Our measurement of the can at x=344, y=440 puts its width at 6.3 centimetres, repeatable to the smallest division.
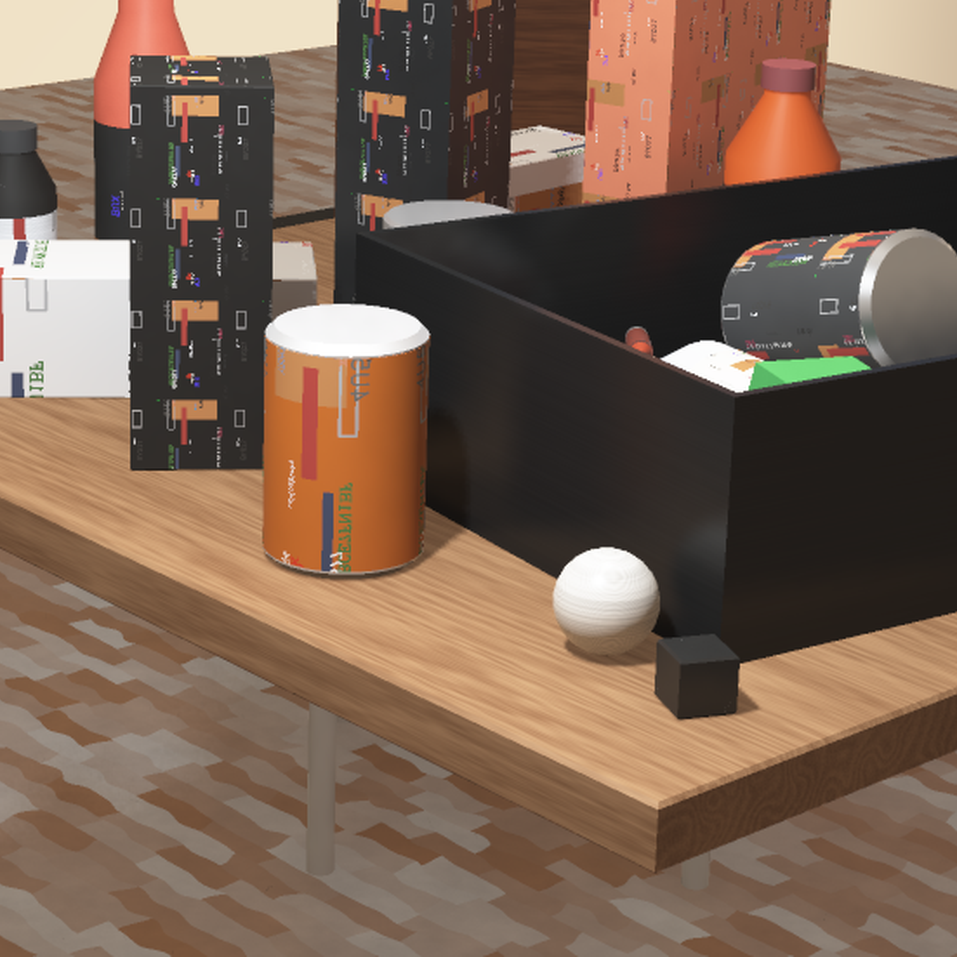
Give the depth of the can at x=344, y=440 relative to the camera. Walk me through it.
Real span ≈ 6.3 cm (from the question)
Endpoints: (265, 441), (426, 442)
Apparent span = sqrt((426 - 265)^2 + (442 - 441)^2) = 161 px
Focal length ≈ 2950 px
Depth = focal length * real span / apparent span = 2950 * 6.3 / 161 = 115.4 cm
